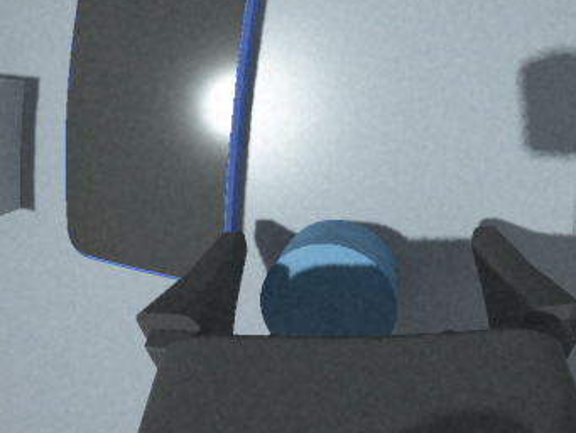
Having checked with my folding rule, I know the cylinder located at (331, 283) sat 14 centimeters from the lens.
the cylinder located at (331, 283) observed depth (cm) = 14
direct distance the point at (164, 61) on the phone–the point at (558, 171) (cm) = 15.7
